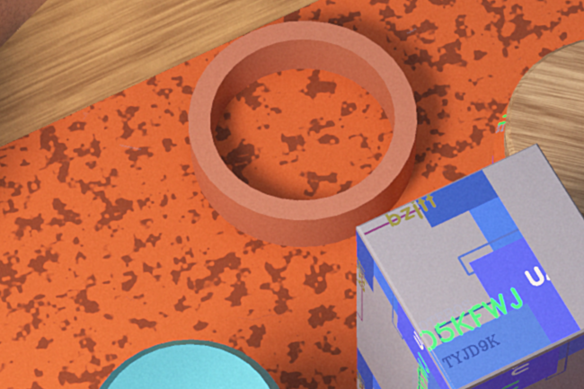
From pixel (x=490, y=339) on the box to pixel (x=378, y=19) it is 13 in.
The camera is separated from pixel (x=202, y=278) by 48 in.
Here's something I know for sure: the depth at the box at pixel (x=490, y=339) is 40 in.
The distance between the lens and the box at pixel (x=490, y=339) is 40 in.
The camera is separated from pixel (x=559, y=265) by 40 in.
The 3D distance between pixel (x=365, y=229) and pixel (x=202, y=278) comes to 9 in.
